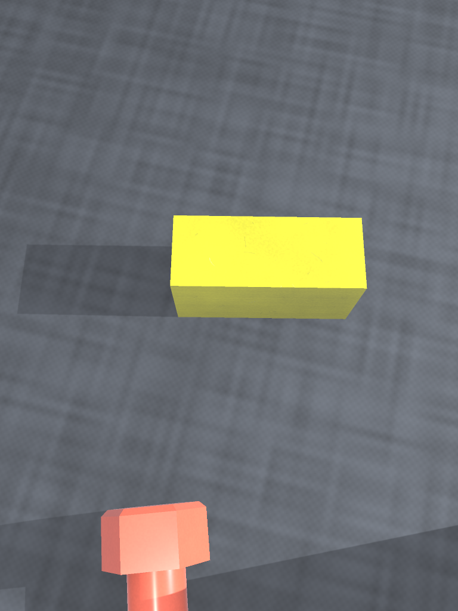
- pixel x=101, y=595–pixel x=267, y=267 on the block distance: 130 mm
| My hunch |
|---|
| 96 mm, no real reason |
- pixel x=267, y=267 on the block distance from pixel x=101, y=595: 130 mm
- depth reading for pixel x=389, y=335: 225 mm
